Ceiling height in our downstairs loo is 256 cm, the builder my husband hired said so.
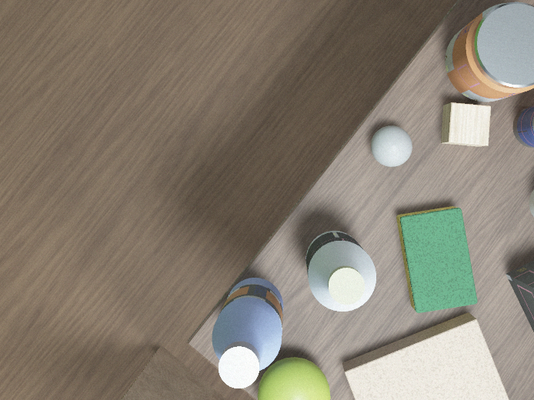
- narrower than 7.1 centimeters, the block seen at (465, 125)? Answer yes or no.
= yes
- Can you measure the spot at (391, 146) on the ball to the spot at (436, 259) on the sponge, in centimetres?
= 12.3
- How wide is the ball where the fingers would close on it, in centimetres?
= 4.1
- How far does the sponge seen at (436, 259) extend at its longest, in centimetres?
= 10
